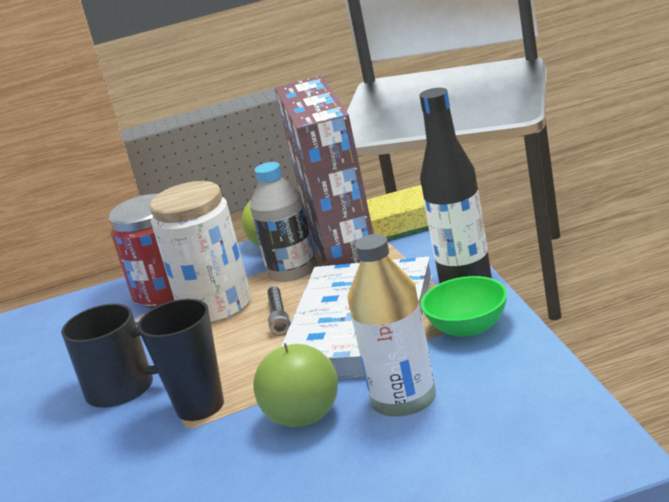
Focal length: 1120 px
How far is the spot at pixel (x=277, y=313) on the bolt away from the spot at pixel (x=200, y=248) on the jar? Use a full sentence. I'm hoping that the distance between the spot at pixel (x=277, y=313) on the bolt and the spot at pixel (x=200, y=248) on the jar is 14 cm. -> The vector from the spot at pixel (x=277, y=313) on the bolt to the spot at pixel (x=200, y=248) on the jar has a length of 11 cm.
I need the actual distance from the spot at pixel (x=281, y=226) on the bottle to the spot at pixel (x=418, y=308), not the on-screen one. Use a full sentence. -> Measured in 3D, the distance from the spot at pixel (x=281, y=226) on the bottle to the spot at pixel (x=418, y=308) is 33 cm.
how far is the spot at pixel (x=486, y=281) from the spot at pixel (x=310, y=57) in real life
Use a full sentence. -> The straight-line distance between the spot at pixel (x=310, y=57) and the spot at pixel (x=486, y=281) is 349 cm.
